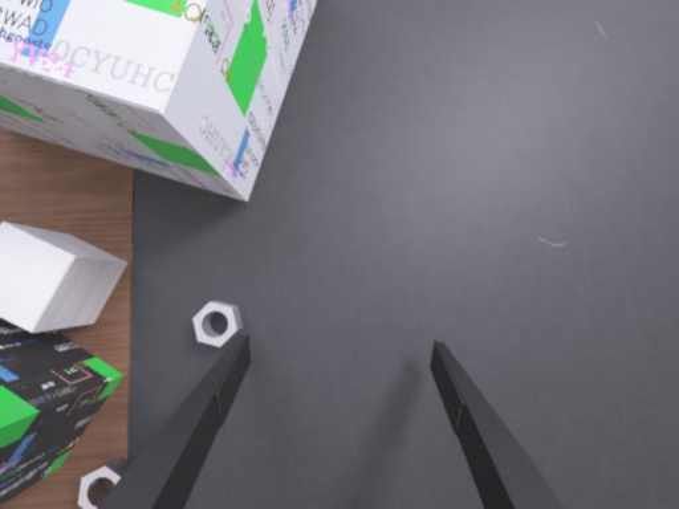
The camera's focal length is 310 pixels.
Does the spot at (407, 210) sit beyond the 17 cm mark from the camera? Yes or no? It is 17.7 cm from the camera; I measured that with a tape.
yes
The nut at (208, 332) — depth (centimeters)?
16.1 cm.
